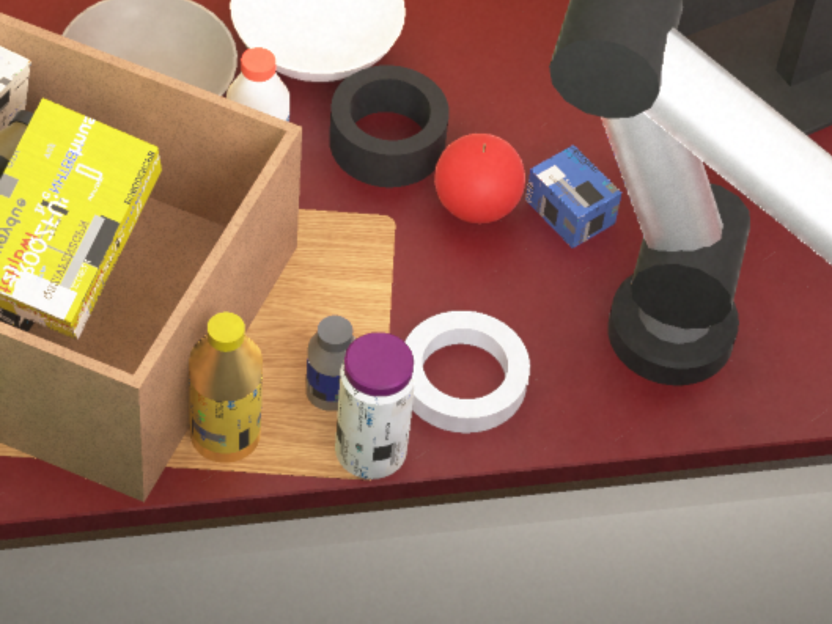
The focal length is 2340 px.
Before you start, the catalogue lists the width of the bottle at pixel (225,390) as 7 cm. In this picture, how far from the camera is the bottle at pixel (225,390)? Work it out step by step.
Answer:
Real size = 7.0 cm (as stated)
Edges: (189, 387), (261, 387)
Size in pixels = 261 − 189 = 72 px
Distance = focal length × real size ÷ size in pixels = 2340 × 7.0 ÷ 72 = 227.5 cm
